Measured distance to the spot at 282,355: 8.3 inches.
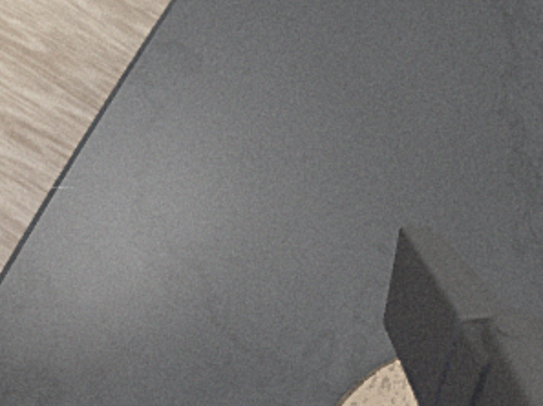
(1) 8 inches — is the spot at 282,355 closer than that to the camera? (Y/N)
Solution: N
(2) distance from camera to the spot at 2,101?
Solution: 39.4 inches
